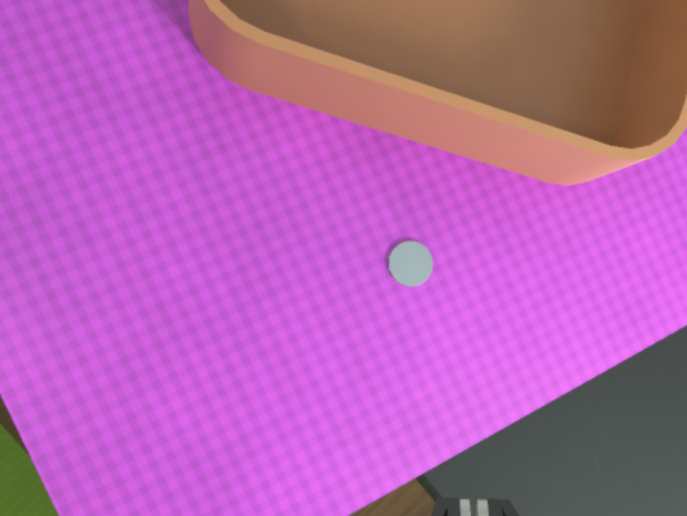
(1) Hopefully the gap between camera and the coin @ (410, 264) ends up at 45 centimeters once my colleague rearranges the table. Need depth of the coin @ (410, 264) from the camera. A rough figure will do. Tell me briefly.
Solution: The camera is separated from the coin @ (410, 264) by 41 centimeters.
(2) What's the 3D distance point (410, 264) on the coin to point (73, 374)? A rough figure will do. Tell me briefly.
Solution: The vector from point (410, 264) on the coin to point (73, 374) has a length of 17 centimeters.
